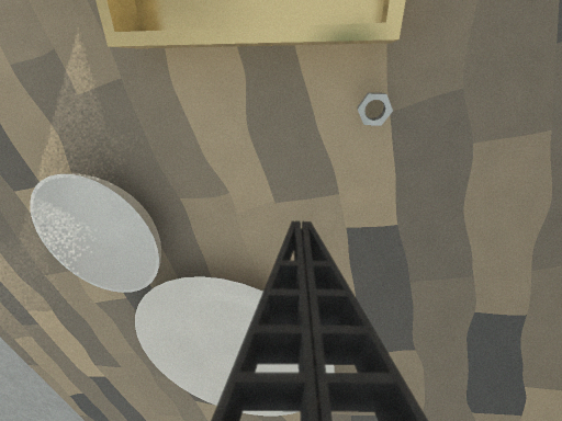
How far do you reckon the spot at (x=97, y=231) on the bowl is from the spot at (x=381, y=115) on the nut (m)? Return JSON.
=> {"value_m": 0.297}
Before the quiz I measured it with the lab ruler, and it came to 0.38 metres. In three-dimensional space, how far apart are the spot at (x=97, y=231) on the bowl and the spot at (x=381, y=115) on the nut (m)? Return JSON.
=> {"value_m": 0.38}
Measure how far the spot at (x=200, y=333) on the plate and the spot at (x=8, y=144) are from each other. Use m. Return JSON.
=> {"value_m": 0.361}
